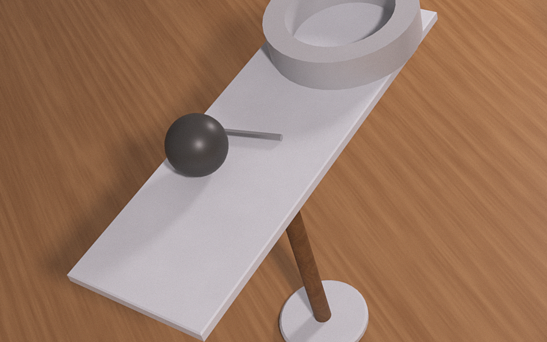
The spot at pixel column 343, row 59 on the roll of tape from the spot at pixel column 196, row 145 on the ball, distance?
The Euclidean distance from the spot at pixel column 343, row 59 on the roll of tape to the spot at pixel column 196, row 145 on the ball measures 4.5 inches.
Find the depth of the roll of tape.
The roll of tape is at a depth of 24.2 inches.
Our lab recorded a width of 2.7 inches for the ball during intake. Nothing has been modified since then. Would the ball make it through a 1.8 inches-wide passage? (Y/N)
N
